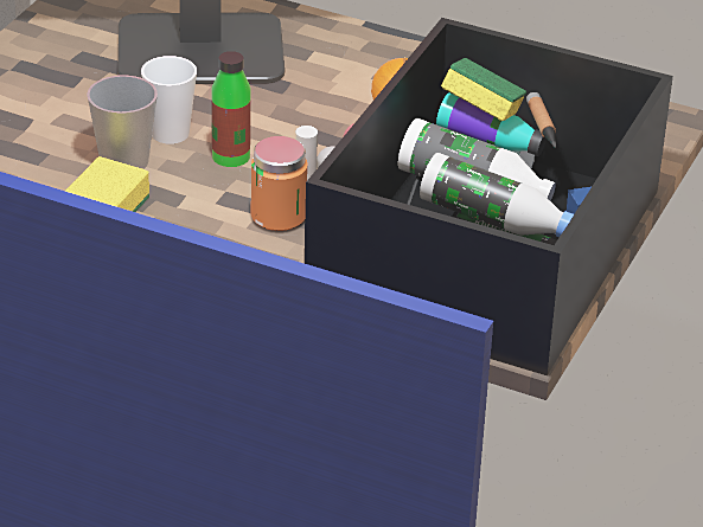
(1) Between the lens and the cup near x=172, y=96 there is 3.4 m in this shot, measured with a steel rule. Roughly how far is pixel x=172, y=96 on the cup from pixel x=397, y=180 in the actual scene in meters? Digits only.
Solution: 0.36
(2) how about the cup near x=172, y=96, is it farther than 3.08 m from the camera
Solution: Yes
